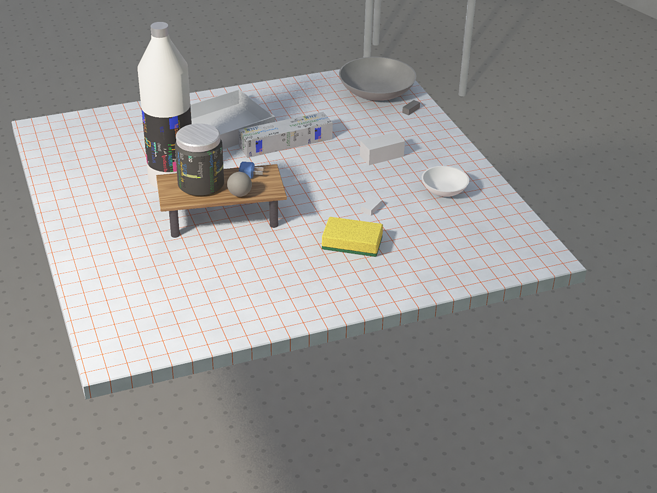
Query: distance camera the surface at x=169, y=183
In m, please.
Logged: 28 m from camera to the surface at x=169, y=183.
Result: I think there's been a mix-up: it looks like 1.92 m, not 28 m.
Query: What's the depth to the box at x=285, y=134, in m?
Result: approximately 2.12 m
